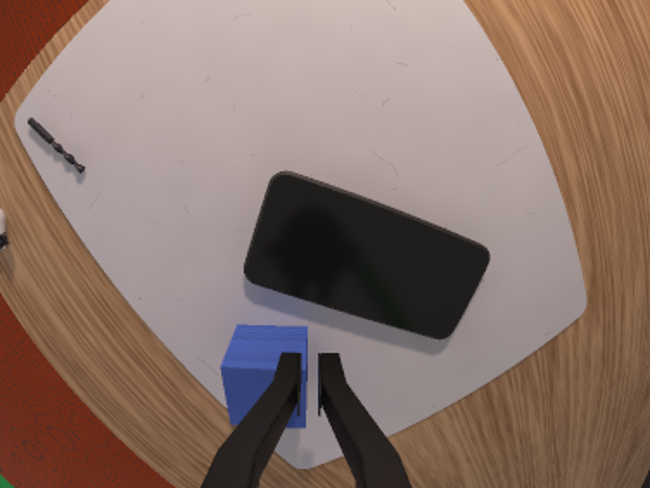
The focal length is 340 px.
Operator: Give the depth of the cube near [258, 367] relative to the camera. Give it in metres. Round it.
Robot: 0.17
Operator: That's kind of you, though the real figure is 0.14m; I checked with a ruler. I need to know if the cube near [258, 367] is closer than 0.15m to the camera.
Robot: yep
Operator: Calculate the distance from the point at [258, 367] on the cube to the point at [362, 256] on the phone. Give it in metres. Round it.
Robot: 0.07
